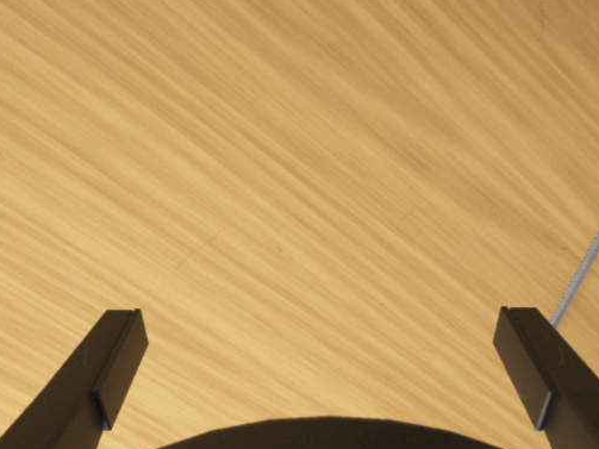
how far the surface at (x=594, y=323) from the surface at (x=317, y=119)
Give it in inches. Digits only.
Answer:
5.9
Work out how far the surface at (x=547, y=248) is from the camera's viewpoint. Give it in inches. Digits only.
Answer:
7.6
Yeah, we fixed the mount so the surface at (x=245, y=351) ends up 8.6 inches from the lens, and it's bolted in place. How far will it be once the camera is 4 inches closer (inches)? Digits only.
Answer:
4.6
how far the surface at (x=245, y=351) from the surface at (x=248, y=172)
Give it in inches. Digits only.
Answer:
3.4
